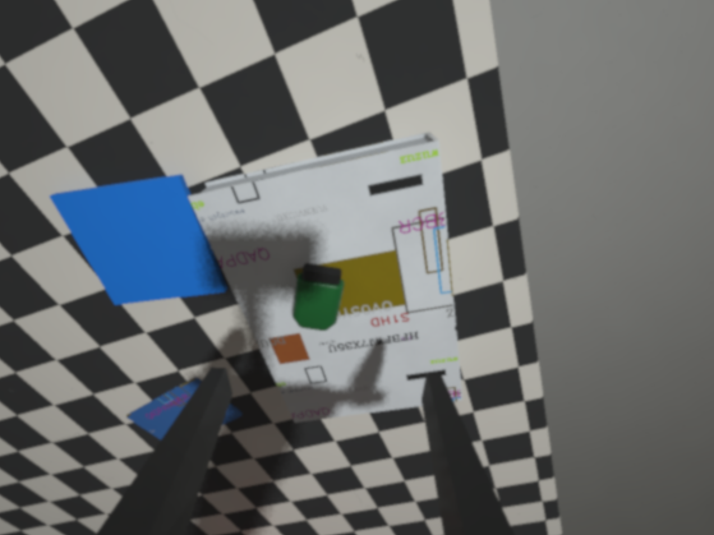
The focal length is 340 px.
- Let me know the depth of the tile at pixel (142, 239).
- Maybe 7.7 inches.
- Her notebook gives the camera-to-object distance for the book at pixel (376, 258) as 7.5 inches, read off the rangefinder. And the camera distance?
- The camera is 7.5 inches from the book at pixel (376, 258).
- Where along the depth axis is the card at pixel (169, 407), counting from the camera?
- The camera is 11.5 inches from the card at pixel (169, 407).
